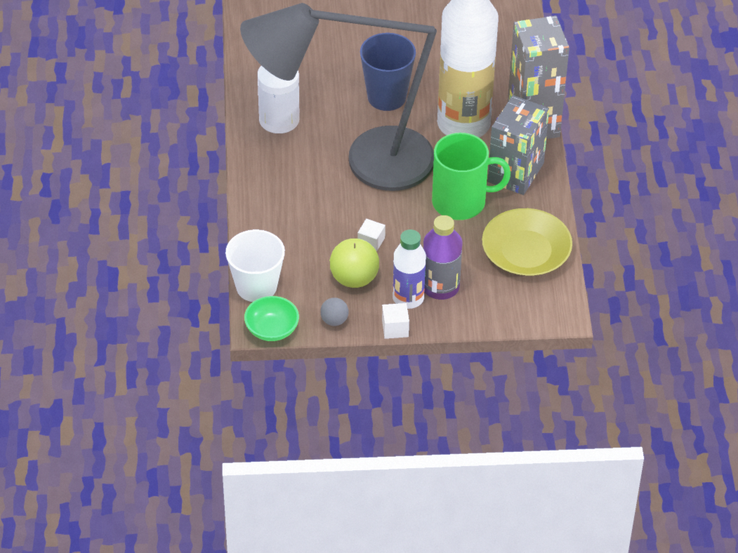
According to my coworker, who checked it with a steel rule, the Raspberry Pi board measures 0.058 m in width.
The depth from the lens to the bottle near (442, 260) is 3.52 m.
